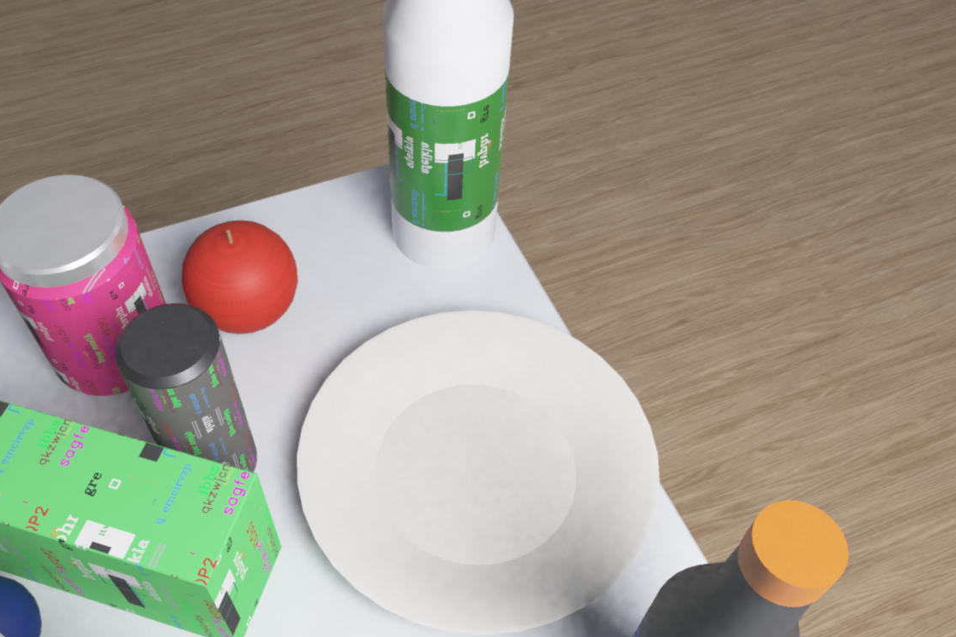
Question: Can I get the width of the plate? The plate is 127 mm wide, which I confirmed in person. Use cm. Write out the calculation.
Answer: Actual size ≈ 12.7 cm, as given
No estimate is needed, so the answer is 12.7 cm.
